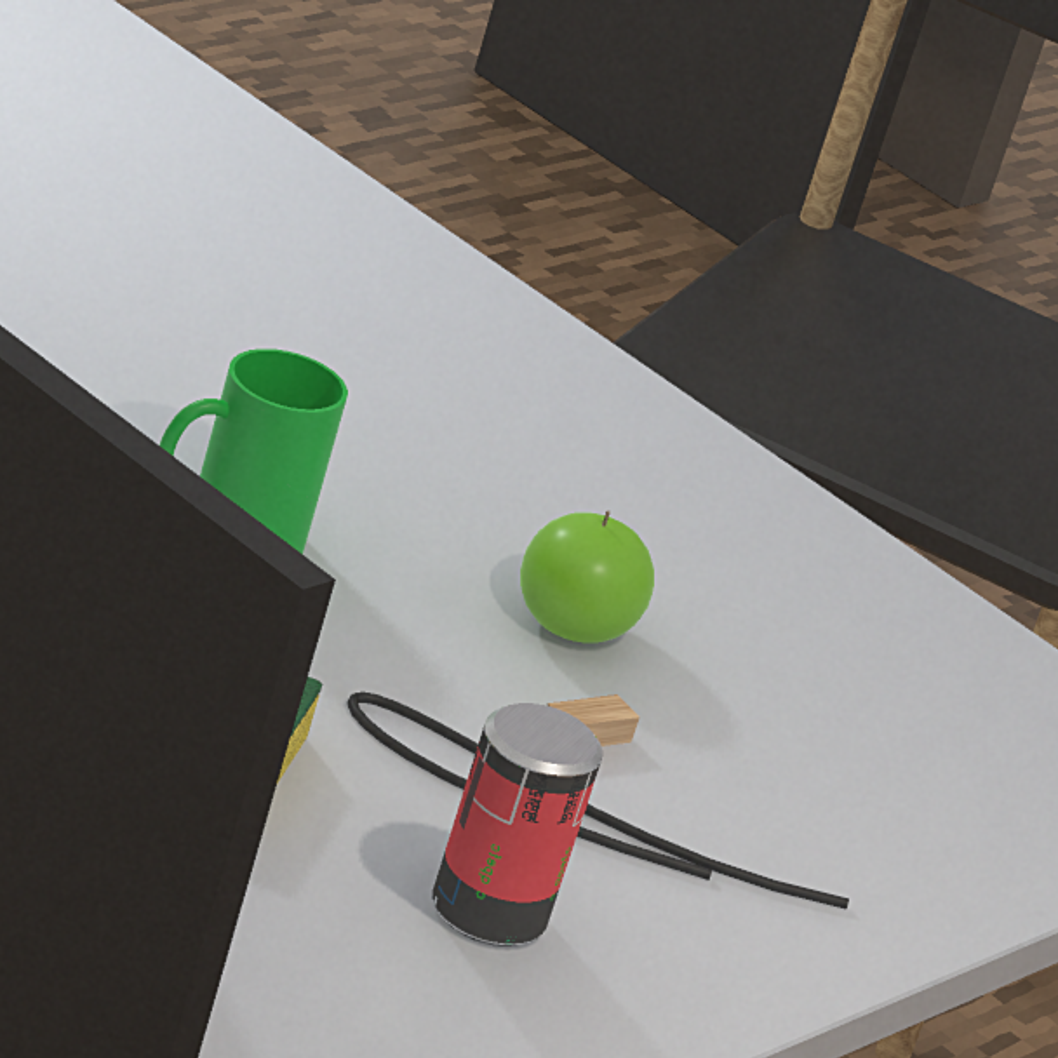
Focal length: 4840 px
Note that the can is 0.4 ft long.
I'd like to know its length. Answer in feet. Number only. 0.4
